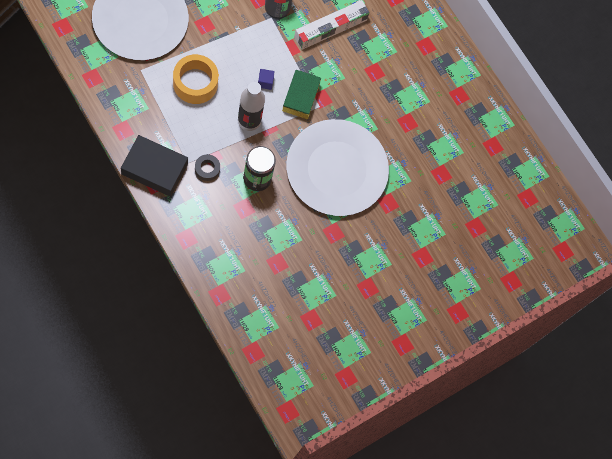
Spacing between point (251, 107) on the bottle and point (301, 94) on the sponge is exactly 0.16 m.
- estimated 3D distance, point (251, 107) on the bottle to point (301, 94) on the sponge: 0.16 m
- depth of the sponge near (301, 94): 2.49 m
